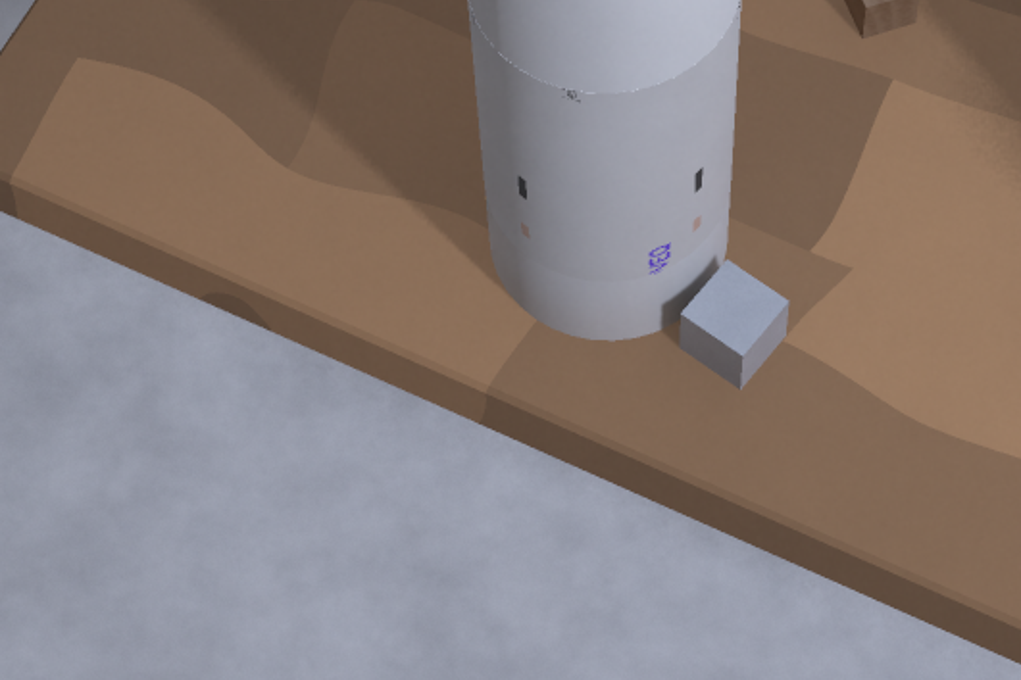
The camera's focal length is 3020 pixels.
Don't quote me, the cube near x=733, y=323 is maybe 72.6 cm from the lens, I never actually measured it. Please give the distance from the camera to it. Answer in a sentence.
It's 92.1 cm away.
